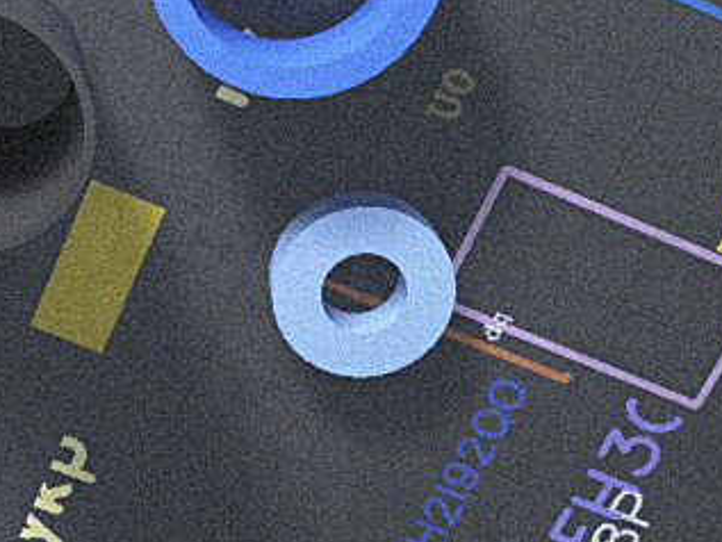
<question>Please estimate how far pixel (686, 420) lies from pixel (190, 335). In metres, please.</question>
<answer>~0.201 m</answer>
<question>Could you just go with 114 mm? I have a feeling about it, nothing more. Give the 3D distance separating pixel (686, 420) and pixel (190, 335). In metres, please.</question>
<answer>~0.201 m</answer>
